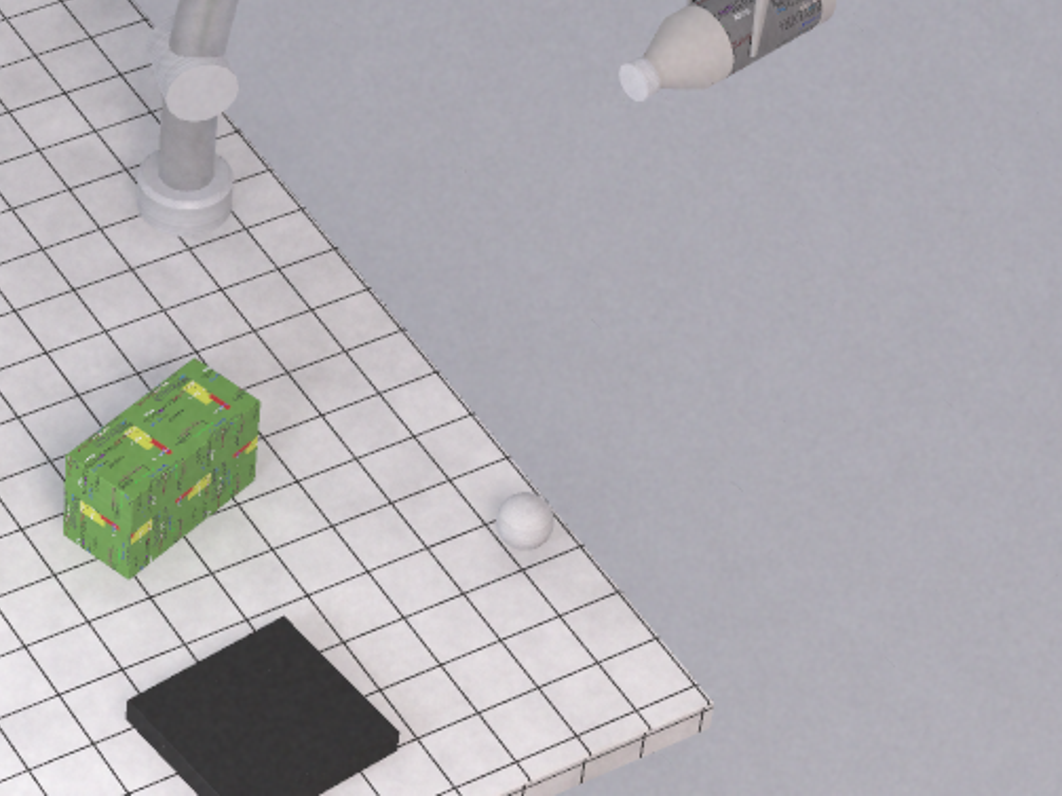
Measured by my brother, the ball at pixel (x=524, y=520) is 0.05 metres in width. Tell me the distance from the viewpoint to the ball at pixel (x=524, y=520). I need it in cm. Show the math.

Actual span ≈ 5.0 cm (given)
Opposite edges: (499, 533), (550, 508)
Span in pixels = √((550 - 499)² + (533 - 508)²) = 57 px
Focal length ≈ 4540 px
Distance = focal length · actual span / span in pixels = 4540 · 5.0 / 57 = 398.2 cm
